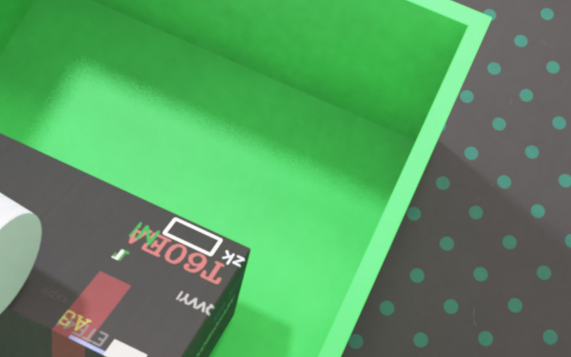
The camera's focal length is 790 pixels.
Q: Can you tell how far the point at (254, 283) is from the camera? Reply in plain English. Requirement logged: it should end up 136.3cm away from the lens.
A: Along the camera's viewing axis, the point at (254, 283) is 49.4cm out.
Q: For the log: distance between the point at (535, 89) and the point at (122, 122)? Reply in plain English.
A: Measured in 3D, the distance from the point at (535, 89) to the point at (122, 122) is 27.7cm.
